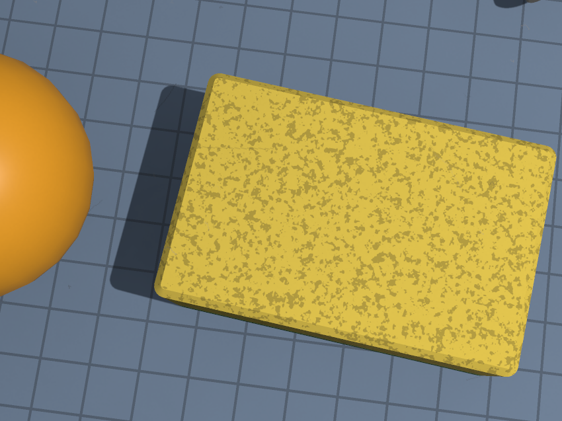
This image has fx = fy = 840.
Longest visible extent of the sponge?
3.7 in
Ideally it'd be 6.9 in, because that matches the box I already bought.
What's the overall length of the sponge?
3.7 in
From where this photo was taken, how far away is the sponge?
8.6 in
